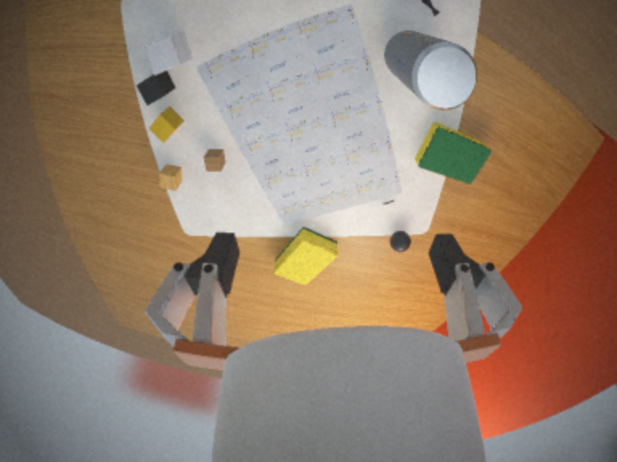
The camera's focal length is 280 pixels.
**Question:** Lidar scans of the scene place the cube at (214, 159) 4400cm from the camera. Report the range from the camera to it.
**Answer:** 4400cm can't be right. It looks like about 37.1cm.

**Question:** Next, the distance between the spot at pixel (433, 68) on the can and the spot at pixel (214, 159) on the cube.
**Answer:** 30.2cm

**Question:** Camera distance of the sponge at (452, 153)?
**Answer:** 34.9cm

